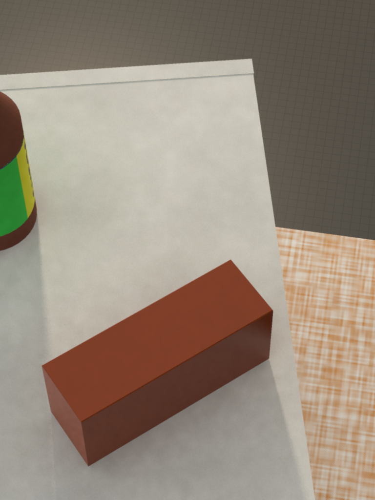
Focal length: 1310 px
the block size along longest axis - 13.4 centimetres
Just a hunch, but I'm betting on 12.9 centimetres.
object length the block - 13.4 centimetres
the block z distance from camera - 70.7 centimetres
